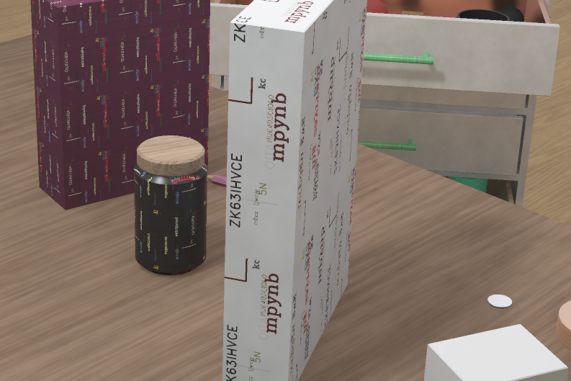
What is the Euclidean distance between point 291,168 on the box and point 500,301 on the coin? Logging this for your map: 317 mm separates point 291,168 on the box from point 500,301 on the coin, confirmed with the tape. 317 mm
